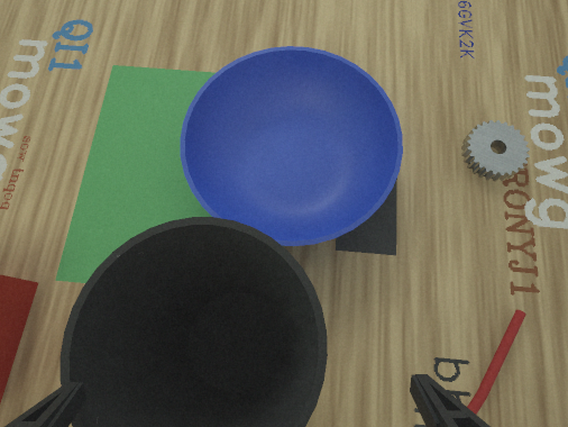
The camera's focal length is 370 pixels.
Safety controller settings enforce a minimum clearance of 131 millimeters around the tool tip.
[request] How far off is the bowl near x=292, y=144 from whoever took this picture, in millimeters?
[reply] Roughly 260 millimeters from the viewpoint.
